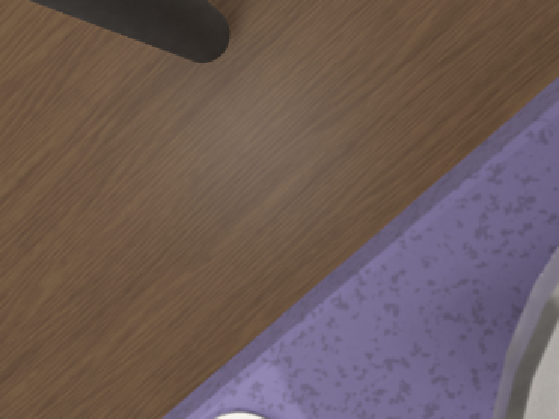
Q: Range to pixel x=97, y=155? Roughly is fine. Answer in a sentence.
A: The camera sees pixel x=97, y=155 at a depth of 1.12m.
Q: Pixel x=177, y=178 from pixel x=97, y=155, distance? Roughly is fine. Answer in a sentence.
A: The distance from pixel x=177, y=178 to pixel x=97, y=155 is 0.14m.
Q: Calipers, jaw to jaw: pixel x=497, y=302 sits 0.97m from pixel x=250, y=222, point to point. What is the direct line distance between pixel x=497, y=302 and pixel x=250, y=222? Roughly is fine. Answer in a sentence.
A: Measured point to point, pixel x=497, y=302 and pixel x=250, y=222 are 0.97m apart.
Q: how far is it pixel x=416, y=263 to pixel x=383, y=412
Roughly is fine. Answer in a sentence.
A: Measured point to point, pixel x=416, y=263 and pixel x=383, y=412 are 0.04m apart.
